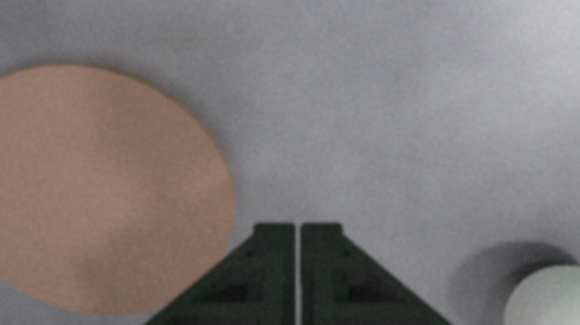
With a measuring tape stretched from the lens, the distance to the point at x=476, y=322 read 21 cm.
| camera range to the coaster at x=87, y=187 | 19 cm. |
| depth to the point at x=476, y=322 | 21 cm. |
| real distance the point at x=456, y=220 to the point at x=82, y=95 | 10 cm. |
